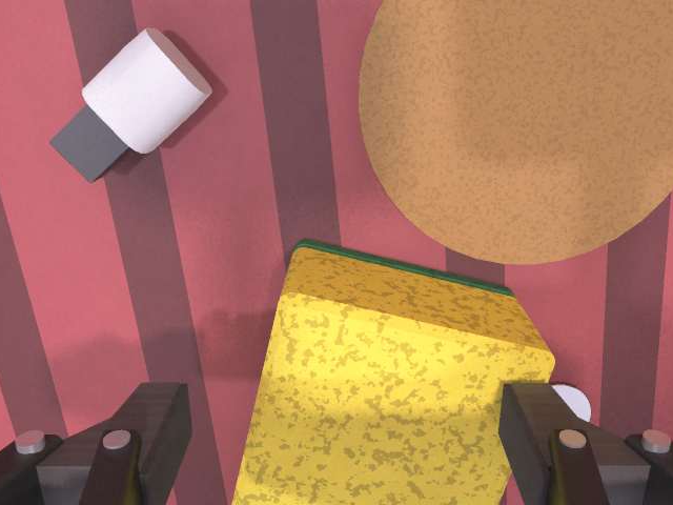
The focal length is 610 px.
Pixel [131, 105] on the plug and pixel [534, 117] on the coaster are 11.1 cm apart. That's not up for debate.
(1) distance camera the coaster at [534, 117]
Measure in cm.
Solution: 17.2 cm.
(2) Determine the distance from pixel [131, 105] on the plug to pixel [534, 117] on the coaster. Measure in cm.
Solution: 11.1 cm.
